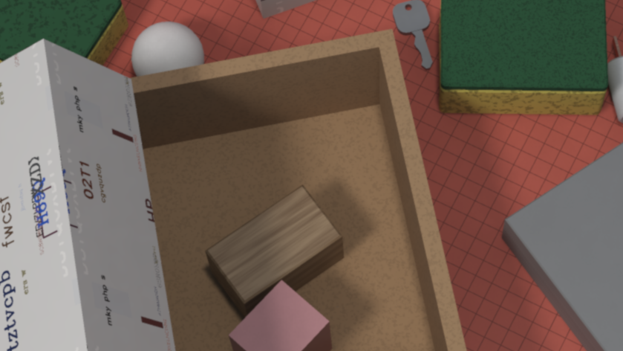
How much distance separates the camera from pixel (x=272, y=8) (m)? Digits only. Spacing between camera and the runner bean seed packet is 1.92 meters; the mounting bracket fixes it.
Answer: 0.98
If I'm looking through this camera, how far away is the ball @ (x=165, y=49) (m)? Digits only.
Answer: 0.94
